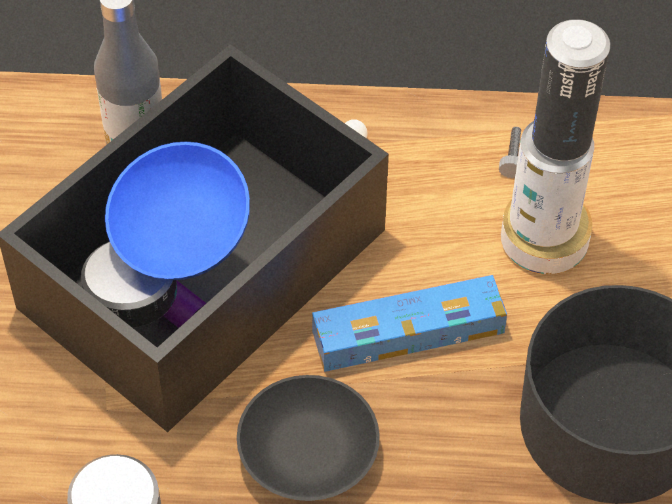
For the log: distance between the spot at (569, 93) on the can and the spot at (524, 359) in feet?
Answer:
Approx. 0.9 feet.
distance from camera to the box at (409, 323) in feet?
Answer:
Approx. 5.3 feet.
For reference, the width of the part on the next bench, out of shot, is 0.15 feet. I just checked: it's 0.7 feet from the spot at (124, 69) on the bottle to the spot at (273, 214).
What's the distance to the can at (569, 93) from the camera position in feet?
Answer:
Approx. 4.9 feet.
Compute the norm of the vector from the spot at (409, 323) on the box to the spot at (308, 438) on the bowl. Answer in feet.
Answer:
Approx. 0.5 feet.
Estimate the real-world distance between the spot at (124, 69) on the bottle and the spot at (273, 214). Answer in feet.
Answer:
0.7 feet.
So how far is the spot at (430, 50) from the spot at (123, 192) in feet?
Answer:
Approx. 4.1 feet.
